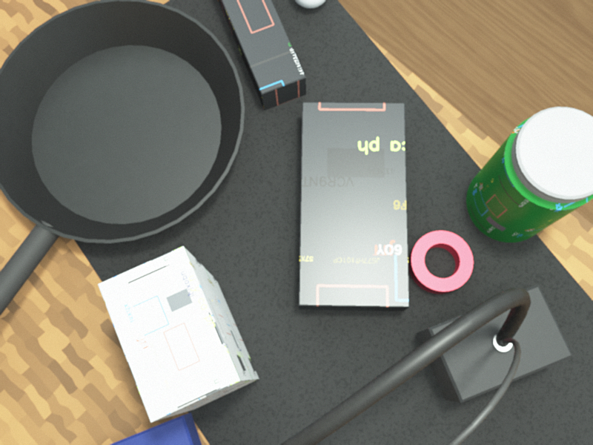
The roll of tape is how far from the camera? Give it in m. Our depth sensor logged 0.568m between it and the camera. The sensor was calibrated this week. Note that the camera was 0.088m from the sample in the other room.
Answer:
0.568
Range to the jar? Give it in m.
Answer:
0.45
